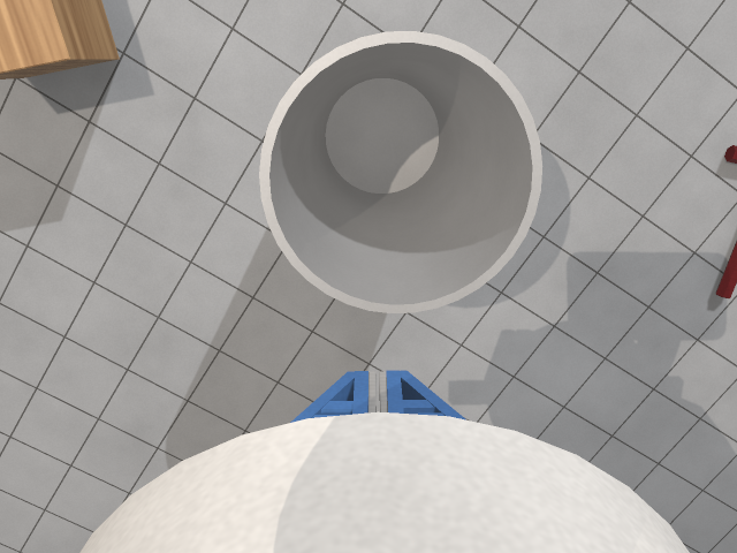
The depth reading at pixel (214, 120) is 29 cm.
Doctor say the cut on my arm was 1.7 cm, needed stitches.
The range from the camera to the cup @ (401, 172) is 29 cm.
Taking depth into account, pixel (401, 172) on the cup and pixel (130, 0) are 14 cm apart.
